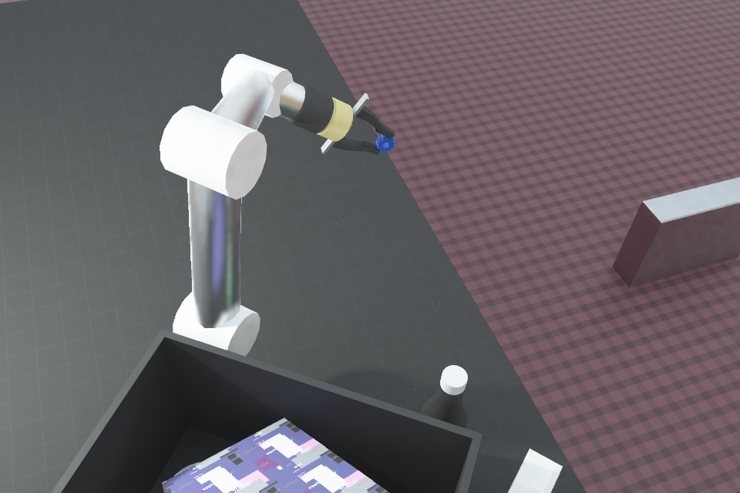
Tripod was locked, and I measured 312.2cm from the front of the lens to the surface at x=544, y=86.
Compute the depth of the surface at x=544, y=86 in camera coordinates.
312.2cm
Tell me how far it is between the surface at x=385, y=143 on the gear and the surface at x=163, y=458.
62.6cm
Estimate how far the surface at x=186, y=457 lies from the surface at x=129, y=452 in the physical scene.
14.1cm
